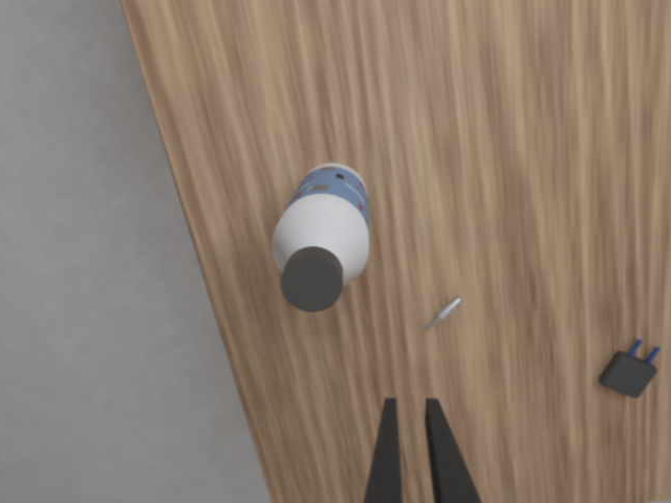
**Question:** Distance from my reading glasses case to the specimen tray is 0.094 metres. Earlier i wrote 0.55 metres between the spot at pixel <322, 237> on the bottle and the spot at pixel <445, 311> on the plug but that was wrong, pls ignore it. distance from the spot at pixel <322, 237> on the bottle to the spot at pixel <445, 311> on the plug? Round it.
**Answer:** 0.2 metres

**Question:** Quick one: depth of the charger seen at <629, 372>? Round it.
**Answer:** 0.43 metres

